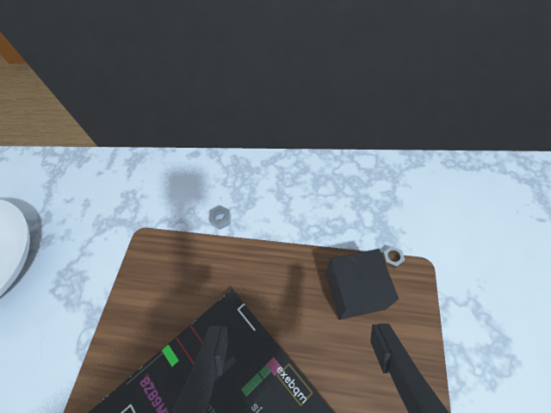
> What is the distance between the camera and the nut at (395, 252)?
27.7 centimeters, roughly.
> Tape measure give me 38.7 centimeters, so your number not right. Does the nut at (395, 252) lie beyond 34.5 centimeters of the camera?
yes
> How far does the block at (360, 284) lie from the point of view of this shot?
That's 32.2 centimeters.
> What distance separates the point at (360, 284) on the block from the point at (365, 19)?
Straight line: 52.6 centimeters.
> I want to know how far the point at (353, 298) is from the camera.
That's 31.5 centimeters.
